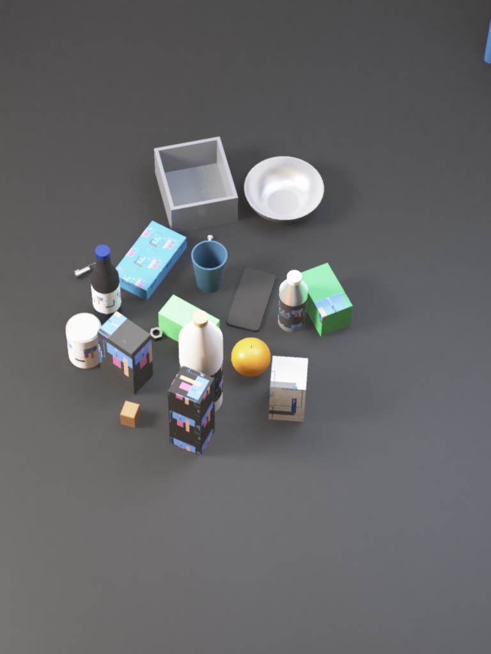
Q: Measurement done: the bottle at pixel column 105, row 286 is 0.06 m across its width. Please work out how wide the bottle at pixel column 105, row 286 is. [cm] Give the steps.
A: True span ~ 6.0 cm, as given
There's nothing to calculate: the width is 6.0 cm.
